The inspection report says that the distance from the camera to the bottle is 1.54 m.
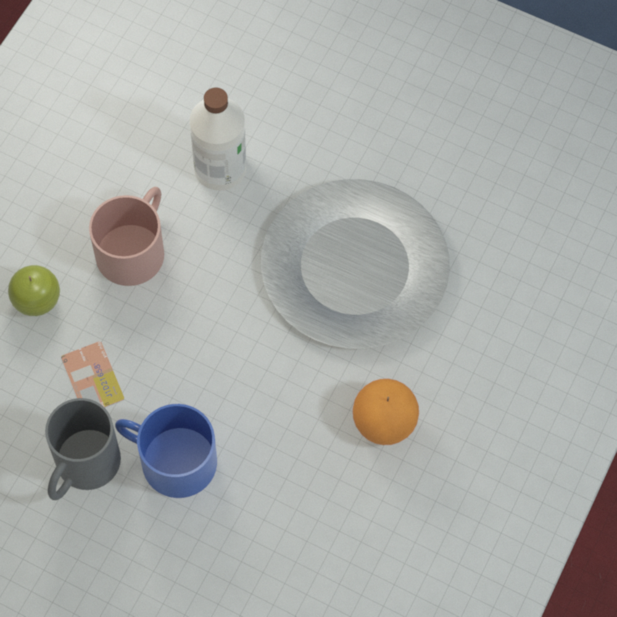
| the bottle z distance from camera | 1.54 m |
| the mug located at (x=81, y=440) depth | 1.51 m |
